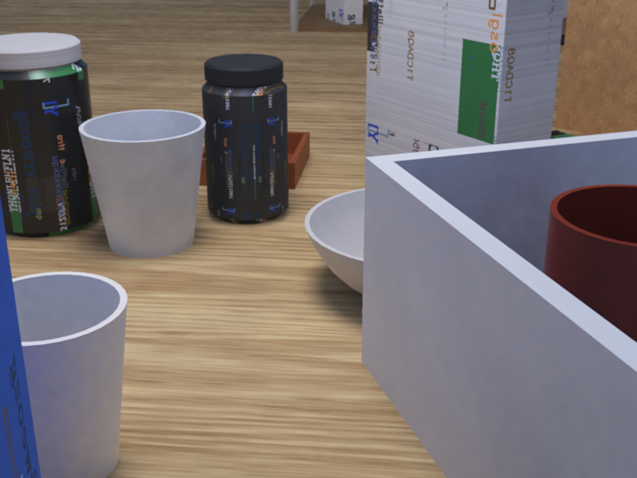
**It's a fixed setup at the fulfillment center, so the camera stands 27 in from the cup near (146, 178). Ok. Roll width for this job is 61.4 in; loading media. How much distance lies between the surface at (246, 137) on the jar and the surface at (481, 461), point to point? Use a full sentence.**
From the surface at (246, 137) on the jar to the surface at (481, 461) it is 16.2 in.

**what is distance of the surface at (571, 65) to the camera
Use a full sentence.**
Seen from the camera, the surface at (571, 65) lies at a depth of 41.5 in.

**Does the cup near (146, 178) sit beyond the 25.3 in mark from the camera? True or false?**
True

